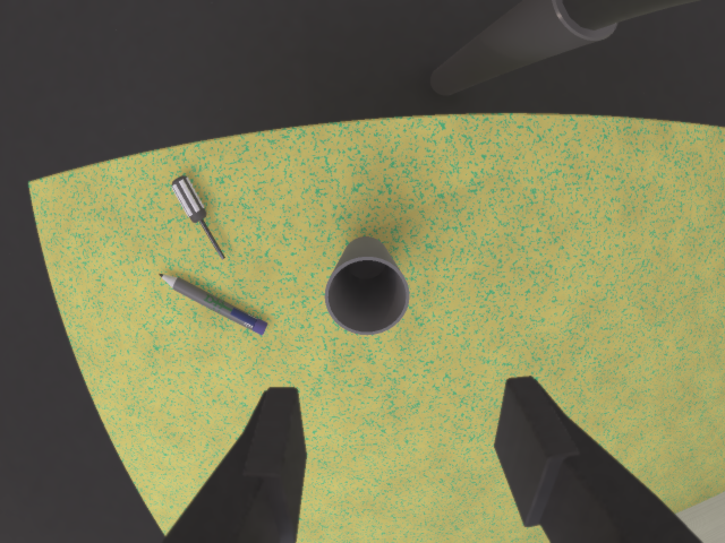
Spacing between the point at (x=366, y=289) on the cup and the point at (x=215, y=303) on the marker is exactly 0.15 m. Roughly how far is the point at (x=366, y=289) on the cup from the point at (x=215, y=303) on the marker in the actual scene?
0.15 m
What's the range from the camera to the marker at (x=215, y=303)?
about 0.397 m
